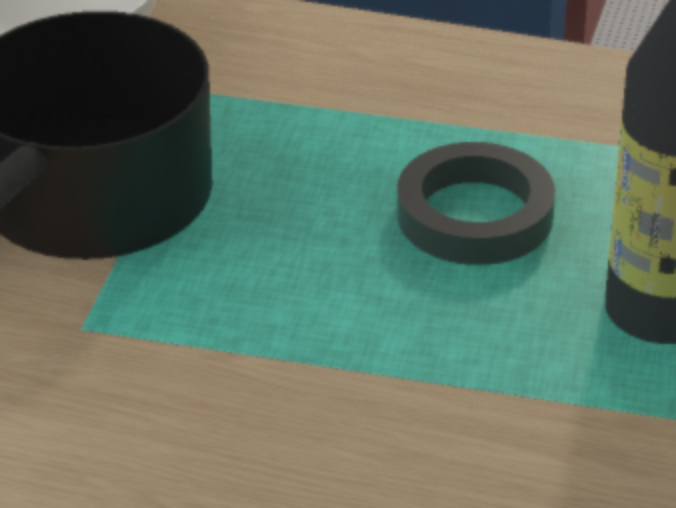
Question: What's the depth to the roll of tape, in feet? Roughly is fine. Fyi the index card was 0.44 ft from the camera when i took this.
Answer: Maybe 4 ft.

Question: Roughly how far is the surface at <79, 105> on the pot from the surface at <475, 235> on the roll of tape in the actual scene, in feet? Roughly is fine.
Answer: That's roughly 1 ft.

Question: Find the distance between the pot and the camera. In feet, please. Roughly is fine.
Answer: Somewhere near 5 ft.

